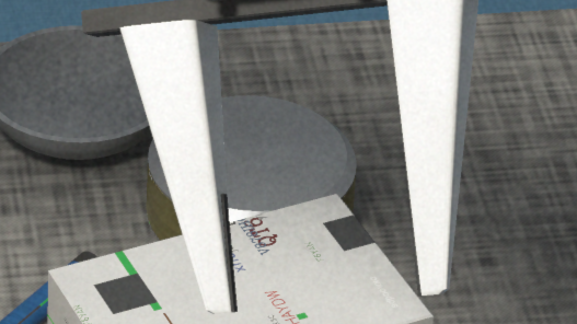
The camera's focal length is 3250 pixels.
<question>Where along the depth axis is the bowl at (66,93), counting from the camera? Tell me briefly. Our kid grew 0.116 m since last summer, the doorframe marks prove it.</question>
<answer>Looks like 1.401 m.</answer>
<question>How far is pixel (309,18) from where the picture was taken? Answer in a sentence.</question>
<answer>The camera is 2.624 m from pixel (309,18).</answer>
